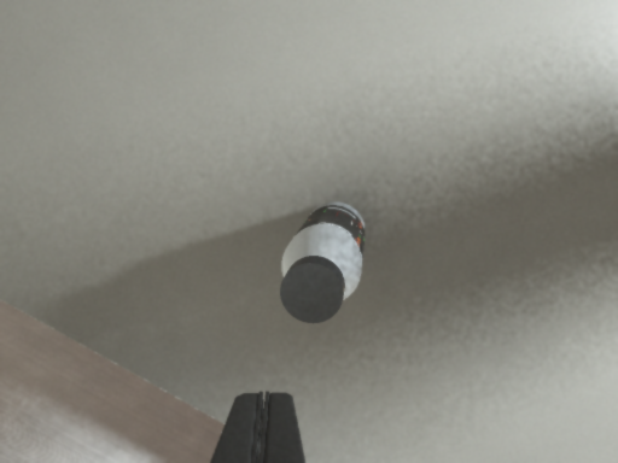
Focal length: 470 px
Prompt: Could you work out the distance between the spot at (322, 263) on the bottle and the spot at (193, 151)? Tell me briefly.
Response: 17.6 centimeters

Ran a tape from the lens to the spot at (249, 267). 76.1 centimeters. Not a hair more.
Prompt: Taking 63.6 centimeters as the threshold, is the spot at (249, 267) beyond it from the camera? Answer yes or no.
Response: yes

